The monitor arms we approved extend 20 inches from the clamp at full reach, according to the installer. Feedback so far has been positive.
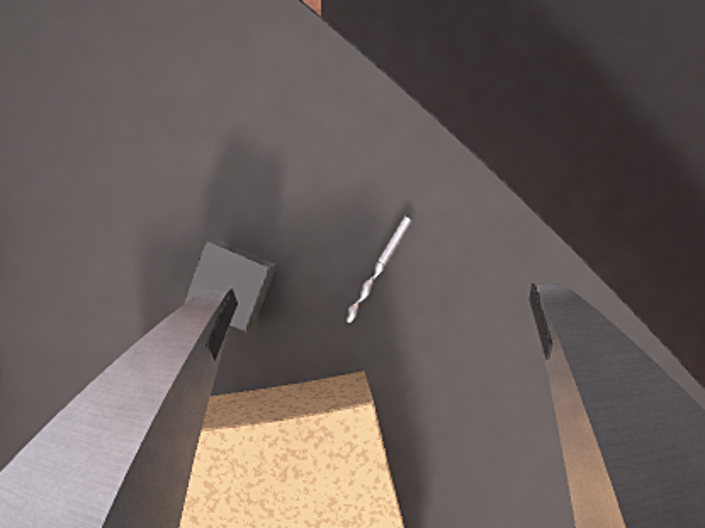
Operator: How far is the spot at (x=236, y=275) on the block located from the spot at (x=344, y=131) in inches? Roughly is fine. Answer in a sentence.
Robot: My estimate is 3 inches.
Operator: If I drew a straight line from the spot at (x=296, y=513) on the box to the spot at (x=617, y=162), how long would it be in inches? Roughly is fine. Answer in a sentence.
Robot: I'd say 20 inches.
